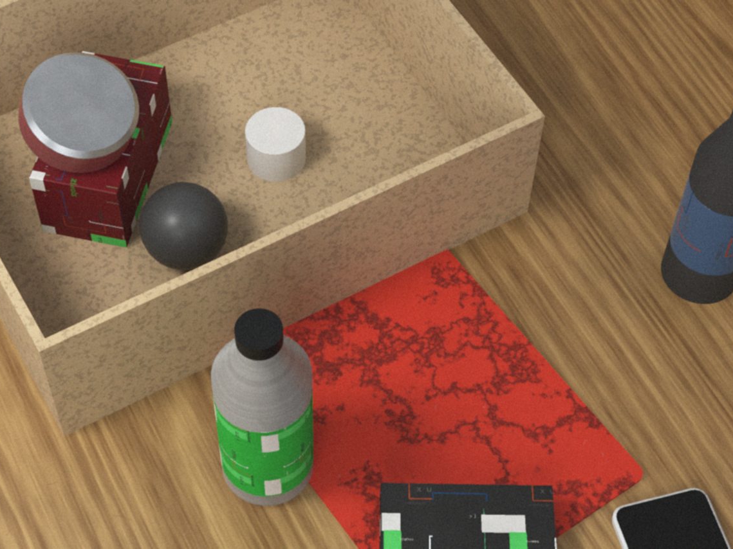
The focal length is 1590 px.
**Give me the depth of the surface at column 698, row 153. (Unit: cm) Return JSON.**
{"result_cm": 111.4}

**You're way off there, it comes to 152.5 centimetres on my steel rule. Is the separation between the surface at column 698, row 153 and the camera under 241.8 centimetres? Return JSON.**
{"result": true}

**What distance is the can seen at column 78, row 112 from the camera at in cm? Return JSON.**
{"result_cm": 157.5}

